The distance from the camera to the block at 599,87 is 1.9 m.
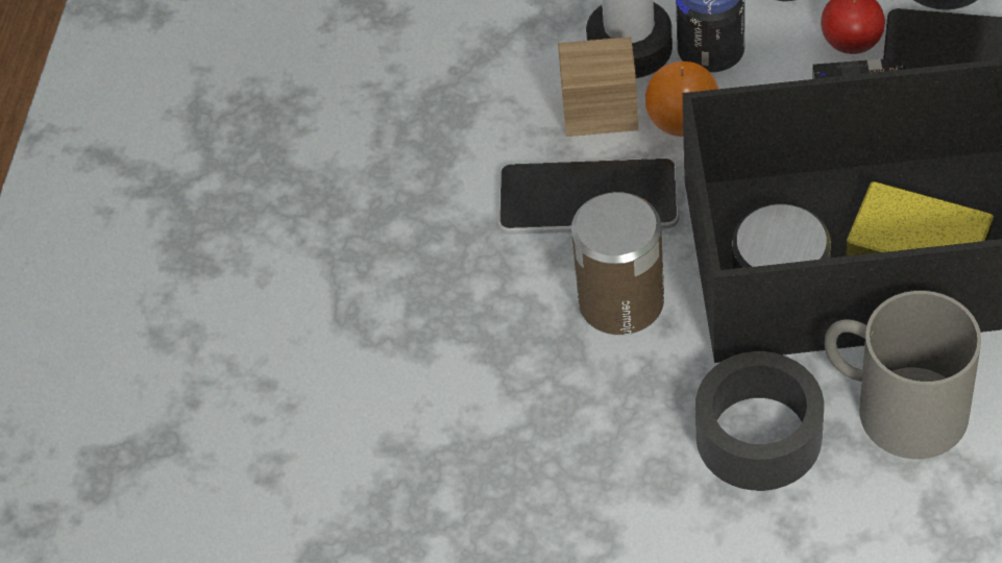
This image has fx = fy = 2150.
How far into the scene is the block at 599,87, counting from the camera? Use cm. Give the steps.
Distance = 190.0 cm (from the question)
No estimate is needed, so the answer is 190.0 cm.
